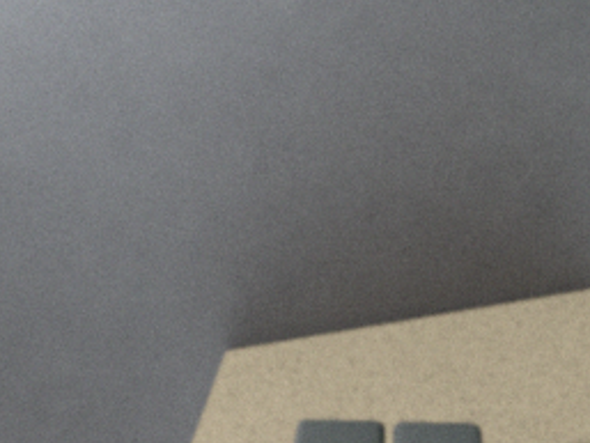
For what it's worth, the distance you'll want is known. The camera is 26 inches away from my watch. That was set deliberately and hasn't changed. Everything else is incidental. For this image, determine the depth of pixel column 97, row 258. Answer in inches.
7
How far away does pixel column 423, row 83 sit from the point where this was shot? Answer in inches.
6
